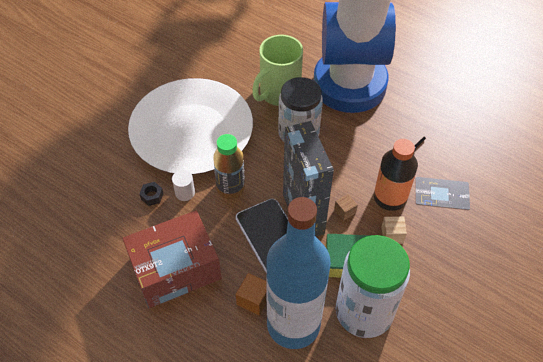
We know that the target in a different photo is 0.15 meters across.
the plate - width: 0.21 meters
